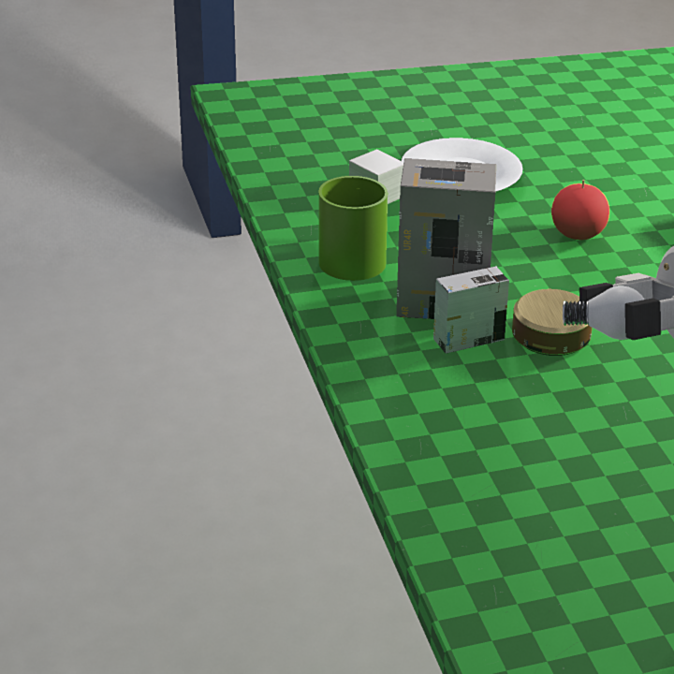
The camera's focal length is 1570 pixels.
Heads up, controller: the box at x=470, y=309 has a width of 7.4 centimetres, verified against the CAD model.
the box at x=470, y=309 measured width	7.4 centimetres
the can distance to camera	158.6 centimetres
